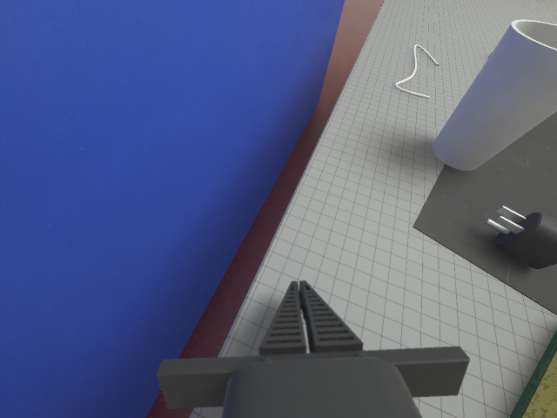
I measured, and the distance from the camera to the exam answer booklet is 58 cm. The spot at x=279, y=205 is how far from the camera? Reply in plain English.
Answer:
103.5 cm, roughly.
